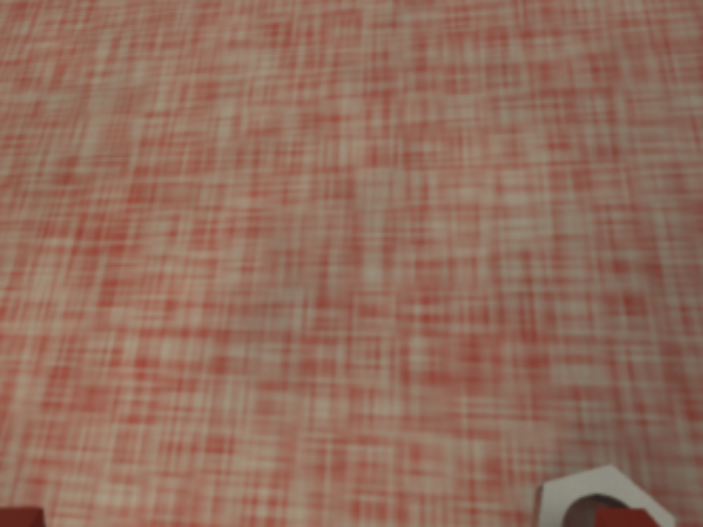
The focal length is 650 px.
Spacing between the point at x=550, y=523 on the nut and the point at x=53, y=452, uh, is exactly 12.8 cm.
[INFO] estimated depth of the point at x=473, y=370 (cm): 17
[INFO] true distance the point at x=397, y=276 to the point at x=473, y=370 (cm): 3.3
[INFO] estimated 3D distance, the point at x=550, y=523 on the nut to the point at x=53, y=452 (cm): 12.8
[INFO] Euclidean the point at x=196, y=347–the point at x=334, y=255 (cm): 4.8
